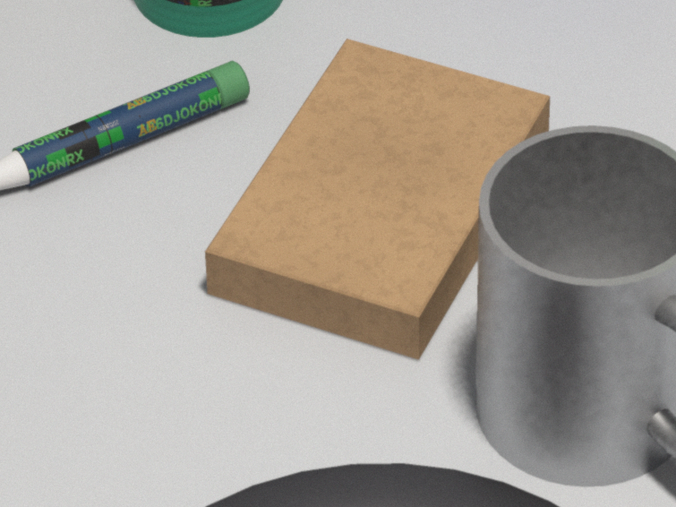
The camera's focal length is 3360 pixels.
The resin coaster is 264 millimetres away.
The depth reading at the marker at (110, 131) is 1173 millimetres.
